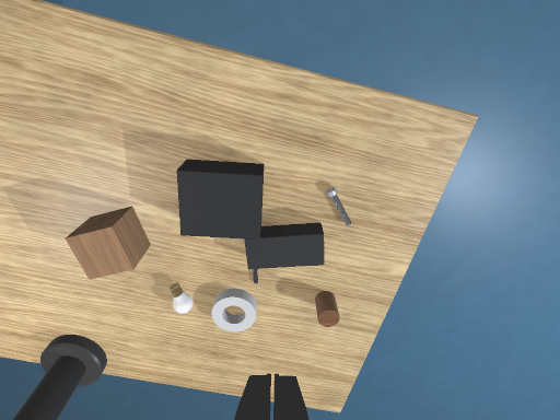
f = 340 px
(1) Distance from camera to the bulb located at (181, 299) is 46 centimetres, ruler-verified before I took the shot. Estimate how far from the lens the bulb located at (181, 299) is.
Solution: 46 centimetres
